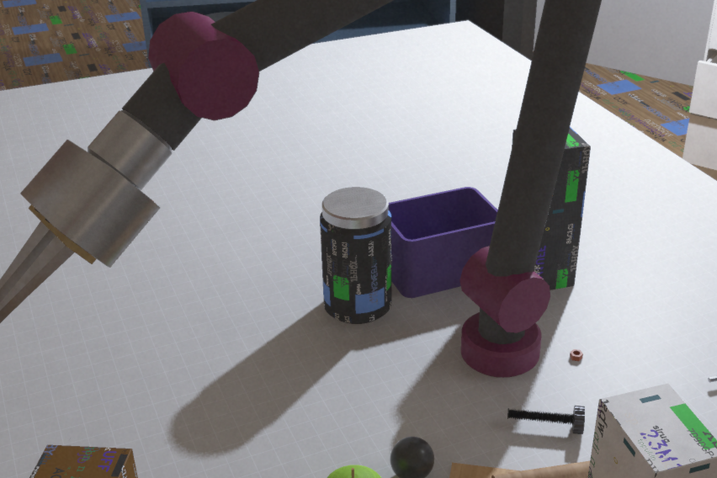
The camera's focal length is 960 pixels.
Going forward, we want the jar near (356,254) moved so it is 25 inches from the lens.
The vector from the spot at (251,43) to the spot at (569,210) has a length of 20 inches.
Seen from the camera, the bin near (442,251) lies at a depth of 46 inches.
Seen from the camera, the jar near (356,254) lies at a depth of 43 inches.
